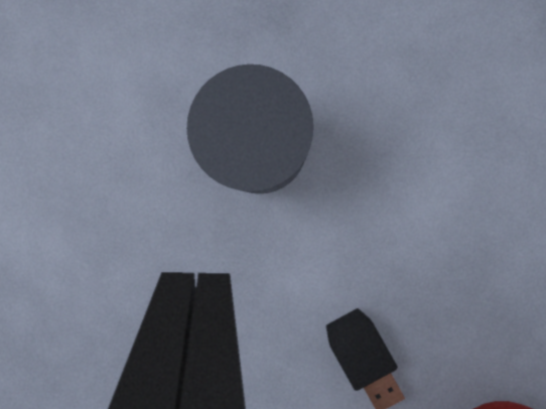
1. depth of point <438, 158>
198 mm
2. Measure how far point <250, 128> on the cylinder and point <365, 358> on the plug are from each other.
99 mm
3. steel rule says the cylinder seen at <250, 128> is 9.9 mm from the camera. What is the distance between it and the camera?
About 148 mm, going by the photo. Is 9.9 mm a typo?
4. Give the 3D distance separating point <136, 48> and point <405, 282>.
143 mm
